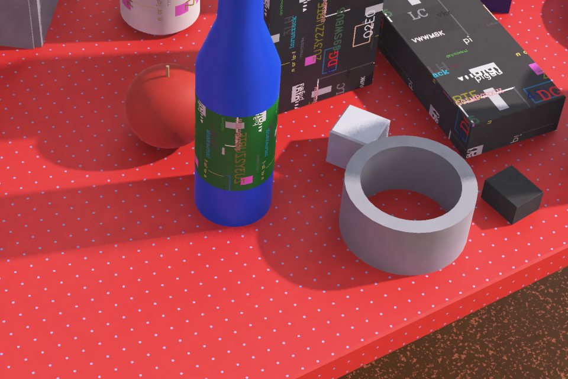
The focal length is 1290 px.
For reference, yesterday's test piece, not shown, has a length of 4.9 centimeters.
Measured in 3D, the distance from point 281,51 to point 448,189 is 17.1 centimeters.
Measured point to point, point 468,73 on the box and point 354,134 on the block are 12.3 centimeters apart.
